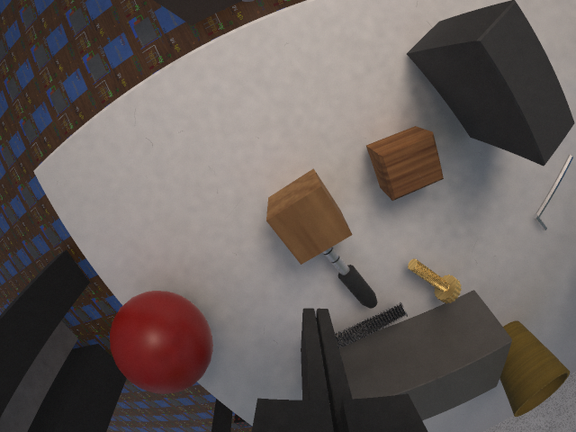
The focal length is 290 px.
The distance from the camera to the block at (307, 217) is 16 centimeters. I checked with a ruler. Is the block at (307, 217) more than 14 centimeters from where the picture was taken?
Yes.
